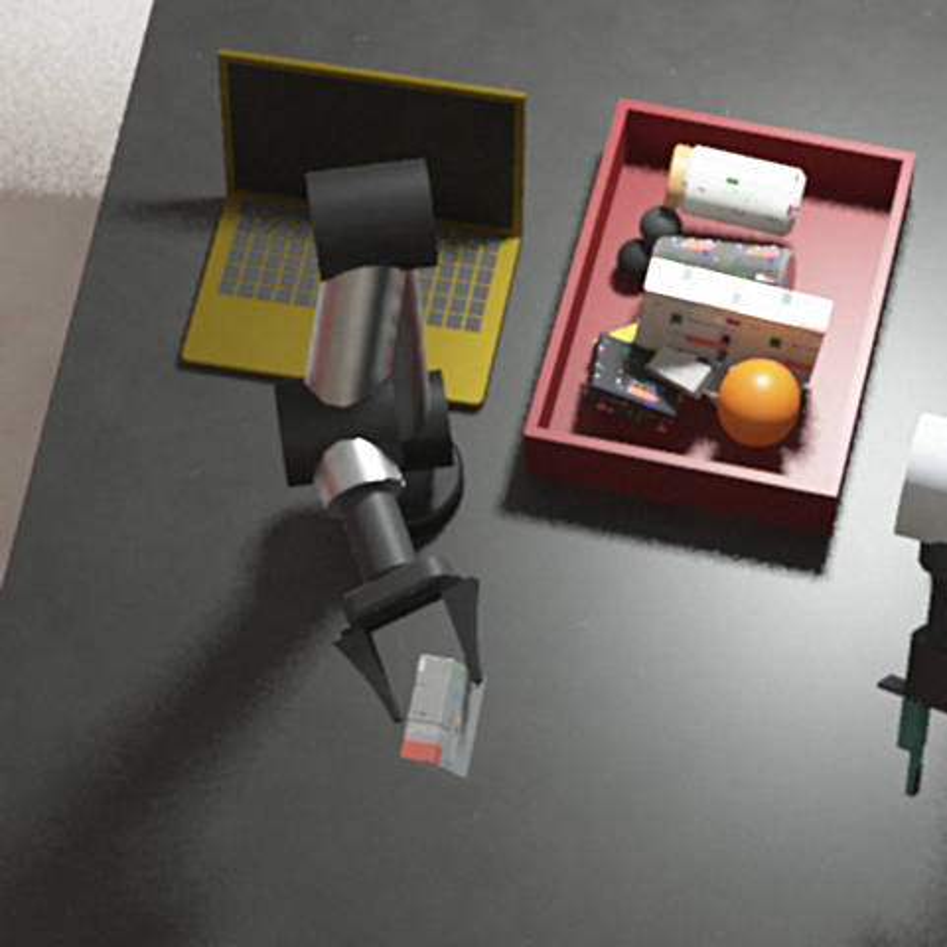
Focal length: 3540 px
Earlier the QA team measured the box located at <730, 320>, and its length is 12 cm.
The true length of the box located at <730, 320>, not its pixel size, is 12 cm.
